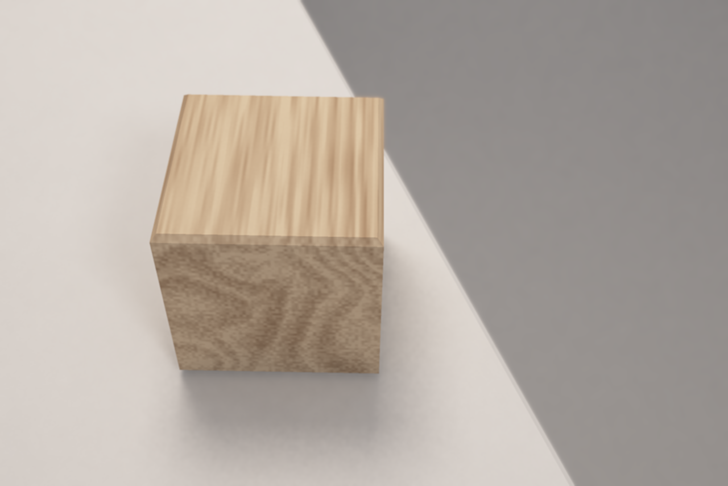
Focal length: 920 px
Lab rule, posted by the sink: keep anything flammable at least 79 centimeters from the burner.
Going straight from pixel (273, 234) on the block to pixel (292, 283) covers 1.4 centimeters.
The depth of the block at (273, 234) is 19.2 centimeters.
